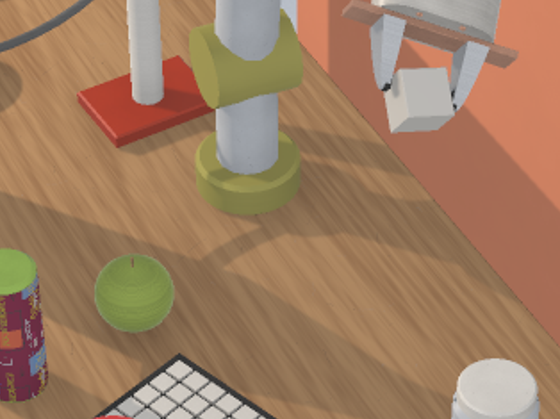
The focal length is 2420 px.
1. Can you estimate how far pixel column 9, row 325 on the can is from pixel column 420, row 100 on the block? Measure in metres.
From pixel column 420, row 100 on the block to pixel column 9, row 325 on the can it is 0.43 metres.
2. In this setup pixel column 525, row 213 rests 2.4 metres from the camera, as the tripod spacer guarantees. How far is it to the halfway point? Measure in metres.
It works out to 1.2 metres.
